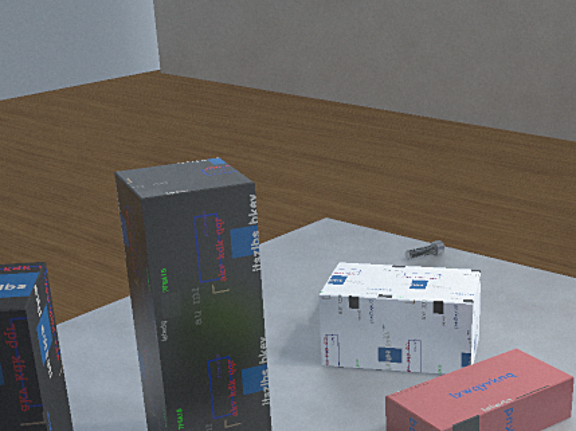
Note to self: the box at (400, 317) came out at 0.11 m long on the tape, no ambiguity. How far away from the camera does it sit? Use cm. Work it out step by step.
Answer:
Real size = 11.0 cm (given)
Edges: (320, 314), (478, 323)
Size in pixels = sqrt((478 - 320)^2 + (323 - 314)^2) = 158 px
Focal length ≈ 990 px
Distance = focal length * real size / size in pixels = 990 * 11.0 / 158 = 68.9 cm
